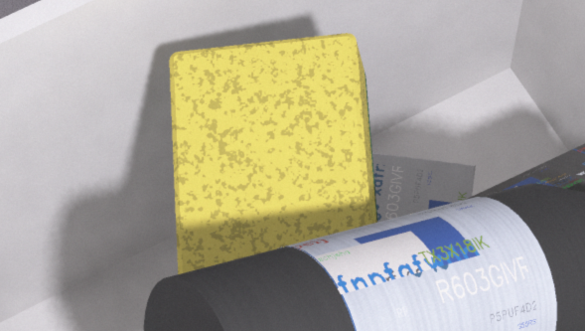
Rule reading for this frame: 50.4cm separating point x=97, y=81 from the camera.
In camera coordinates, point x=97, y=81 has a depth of 50.4cm.
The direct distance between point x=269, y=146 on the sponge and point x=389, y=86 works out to 16cm.
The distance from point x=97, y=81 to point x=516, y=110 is 21cm.
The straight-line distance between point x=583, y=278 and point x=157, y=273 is 23.9cm.
